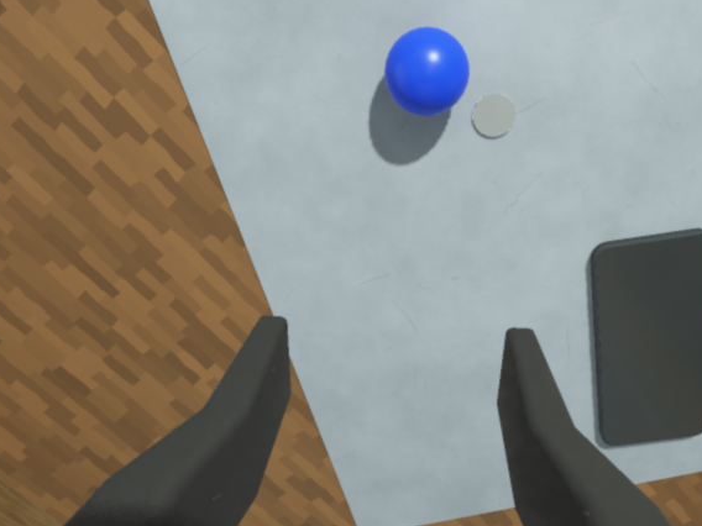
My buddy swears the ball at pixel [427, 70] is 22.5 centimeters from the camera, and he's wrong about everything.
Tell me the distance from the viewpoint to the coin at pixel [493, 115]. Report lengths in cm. Depth: 32.5 centimeters.
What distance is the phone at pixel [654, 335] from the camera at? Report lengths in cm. Approximately 35.8 centimeters.
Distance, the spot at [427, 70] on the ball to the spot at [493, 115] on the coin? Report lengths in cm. approx 6.1 centimeters
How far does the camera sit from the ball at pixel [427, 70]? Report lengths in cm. Somewhere near 28.1 centimeters.
